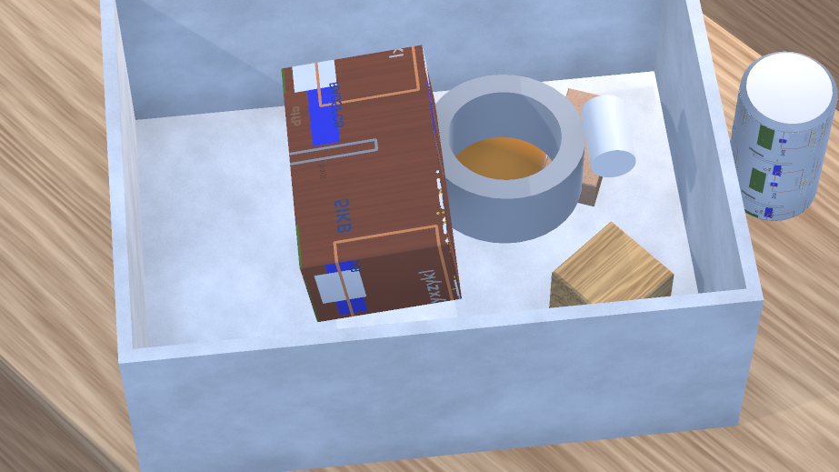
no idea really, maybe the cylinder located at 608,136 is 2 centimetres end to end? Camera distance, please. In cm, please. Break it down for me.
Actual size ~ 5.5 cm
Opposite edges: (600, 95), (615, 176)
Apparent size = sqrt((615 - 600)**2 + (176 - 95)**2) = 82 px
Focal length ~ 2620 px
Depth = focal length * actual size / apparent size = 2620 * 5.5 / 82 = 175.7 cm
